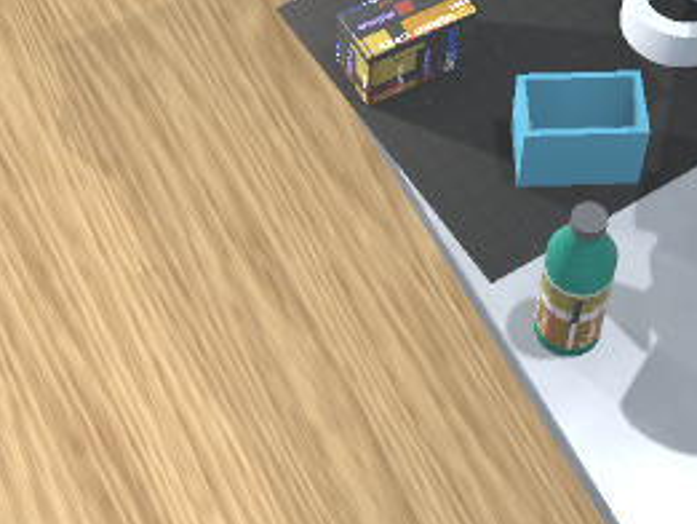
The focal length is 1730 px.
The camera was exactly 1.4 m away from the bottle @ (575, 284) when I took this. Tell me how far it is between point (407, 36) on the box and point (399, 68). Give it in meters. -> 0.04 m.
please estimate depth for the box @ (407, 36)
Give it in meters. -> 1.59 m.
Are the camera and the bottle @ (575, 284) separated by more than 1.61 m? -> No.
